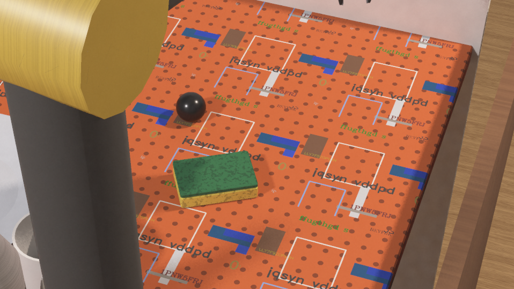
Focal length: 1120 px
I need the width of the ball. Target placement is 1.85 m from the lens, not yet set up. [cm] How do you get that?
Distance from the camera ~ 145.7 cm
Edge pixels: (176, 106), (205, 106)
Apparent size = 205 - 176 = 29 px
Actual size = distance from the camera * apparent size / focal length = 145.7 * 29 / 1120 = 3.8 cm
